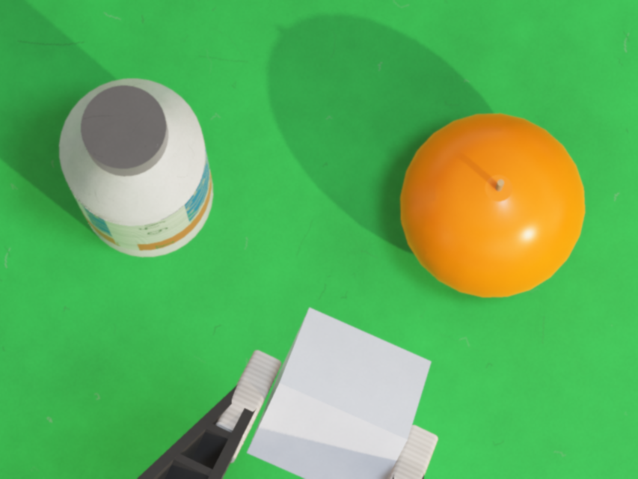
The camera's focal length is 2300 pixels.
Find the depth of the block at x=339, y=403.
0.667 m.
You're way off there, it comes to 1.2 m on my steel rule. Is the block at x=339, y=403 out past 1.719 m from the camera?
No.
